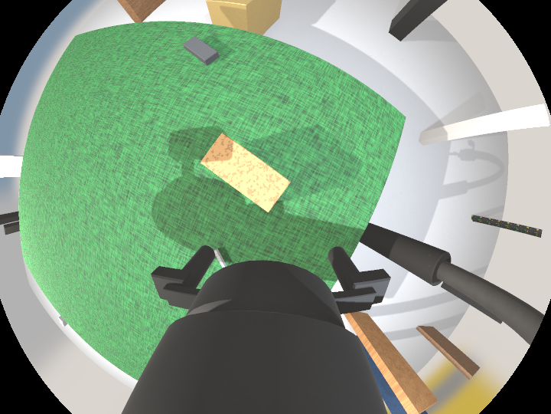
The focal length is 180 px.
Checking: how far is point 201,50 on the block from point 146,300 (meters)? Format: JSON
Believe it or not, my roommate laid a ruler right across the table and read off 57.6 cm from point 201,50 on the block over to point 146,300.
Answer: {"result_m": 0.576}
